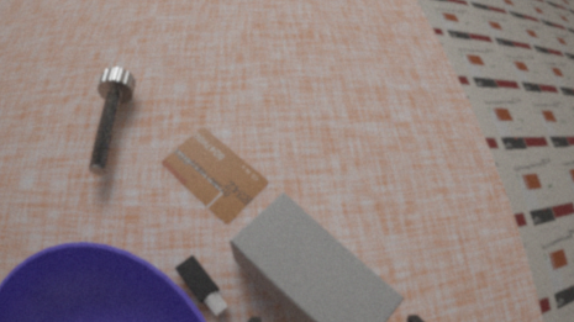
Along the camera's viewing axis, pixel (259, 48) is 38.4 centimeters out.
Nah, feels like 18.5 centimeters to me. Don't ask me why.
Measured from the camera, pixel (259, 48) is 38.4 centimeters away.
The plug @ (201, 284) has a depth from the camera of 24.2 centimeters.
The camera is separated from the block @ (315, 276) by 20.8 centimeters.
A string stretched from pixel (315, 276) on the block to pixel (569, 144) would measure 197.7 centimeters.
